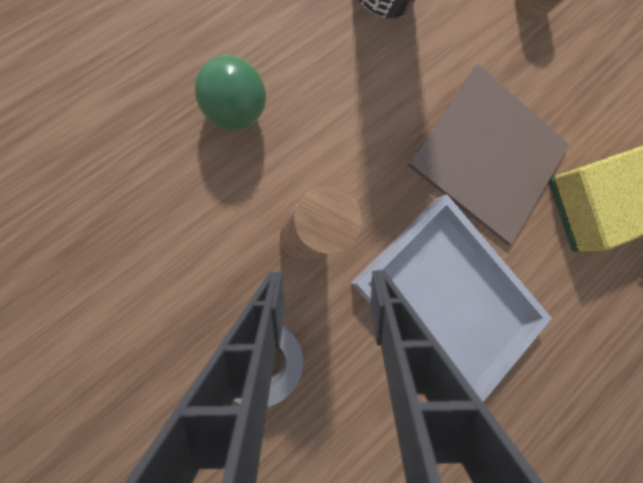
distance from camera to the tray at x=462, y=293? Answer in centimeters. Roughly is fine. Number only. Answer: 28
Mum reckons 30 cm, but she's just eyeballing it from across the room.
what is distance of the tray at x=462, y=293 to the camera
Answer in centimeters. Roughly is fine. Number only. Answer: 28
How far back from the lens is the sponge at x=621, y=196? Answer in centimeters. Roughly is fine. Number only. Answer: 28
